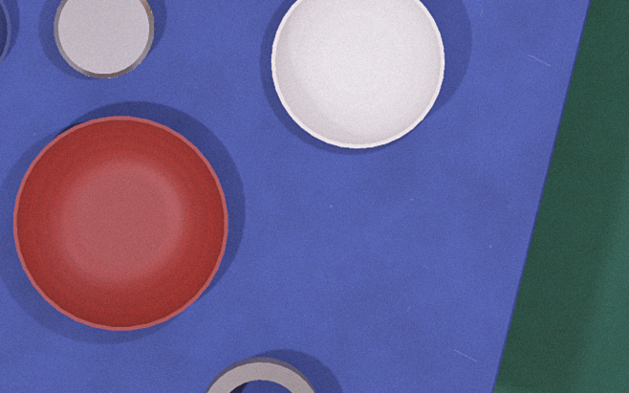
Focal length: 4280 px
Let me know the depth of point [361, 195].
about 367 centimetres
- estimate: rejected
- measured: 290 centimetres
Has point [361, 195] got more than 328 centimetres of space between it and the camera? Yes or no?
no
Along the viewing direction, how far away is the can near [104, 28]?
about 286 centimetres
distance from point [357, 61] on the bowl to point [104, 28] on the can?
about 17 centimetres
